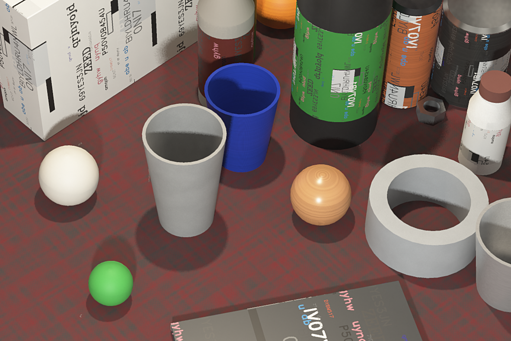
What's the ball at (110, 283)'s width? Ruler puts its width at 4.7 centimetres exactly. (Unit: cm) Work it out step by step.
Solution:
Real span = 4.7 cm (as stated)
So the width is 4.7 cm.
